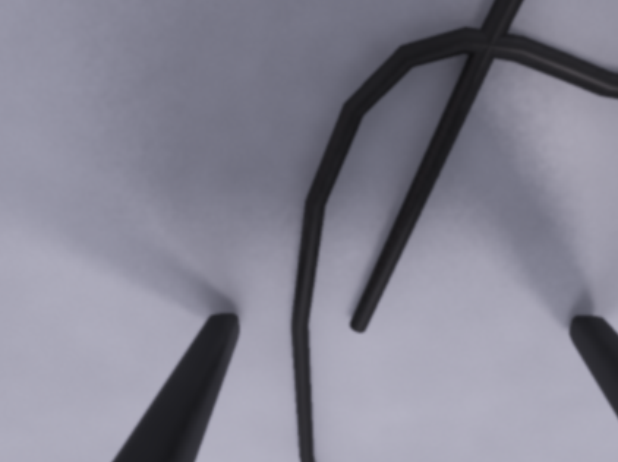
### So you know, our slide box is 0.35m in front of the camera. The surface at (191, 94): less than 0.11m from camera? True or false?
true

